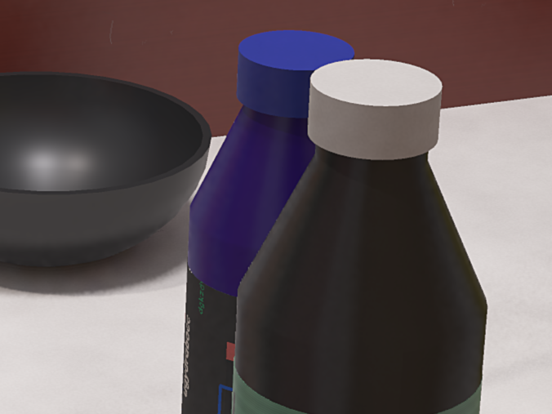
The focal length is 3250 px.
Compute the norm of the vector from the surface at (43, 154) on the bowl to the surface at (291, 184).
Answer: 307 mm.
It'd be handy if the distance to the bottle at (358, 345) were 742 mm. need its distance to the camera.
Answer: 736 mm.
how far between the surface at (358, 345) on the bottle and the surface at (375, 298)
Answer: 11 mm.
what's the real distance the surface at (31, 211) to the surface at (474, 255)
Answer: 160 mm.
